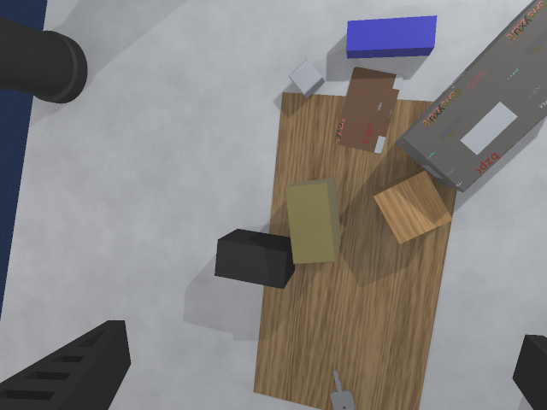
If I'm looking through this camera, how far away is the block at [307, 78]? Approximately 39.1 cm
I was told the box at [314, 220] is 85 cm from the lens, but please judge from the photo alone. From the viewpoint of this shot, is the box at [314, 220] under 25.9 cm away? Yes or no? No
